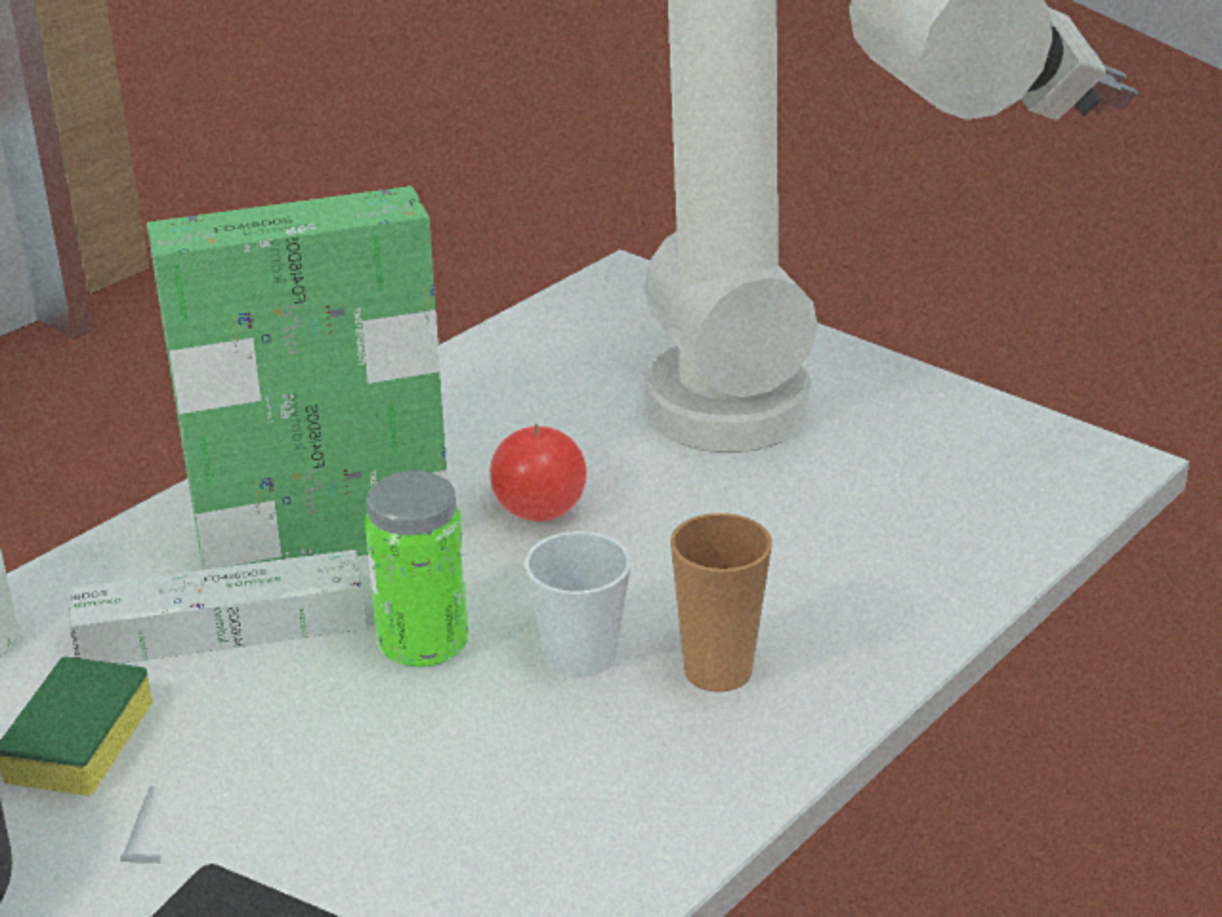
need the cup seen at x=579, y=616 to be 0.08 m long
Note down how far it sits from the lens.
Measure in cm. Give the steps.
True span: about 9.7 cm
Edges: (578, 532), (578, 675)
Apparent span = 675 - 532 = 143 px
Focal length: about 1870 px
Distance = focal length * true span / apparent span = 1870 * 9.7 / 143 = 126.8 cm
